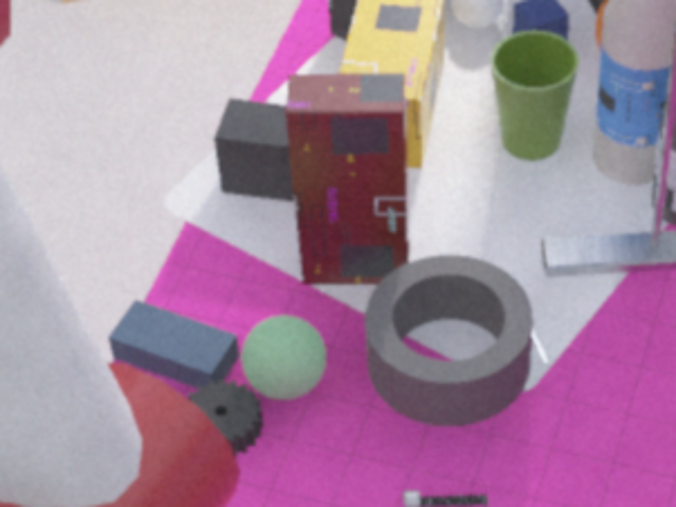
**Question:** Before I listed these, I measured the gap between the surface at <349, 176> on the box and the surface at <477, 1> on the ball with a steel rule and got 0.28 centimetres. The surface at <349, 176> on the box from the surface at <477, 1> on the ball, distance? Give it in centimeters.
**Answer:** I think there's been a mix-up: it looks like 29 centimetres, not 0.28 centimetres.

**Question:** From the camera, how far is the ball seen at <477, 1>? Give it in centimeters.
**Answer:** 148 centimetres

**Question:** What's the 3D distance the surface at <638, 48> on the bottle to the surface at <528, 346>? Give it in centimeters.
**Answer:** 22 centimetres

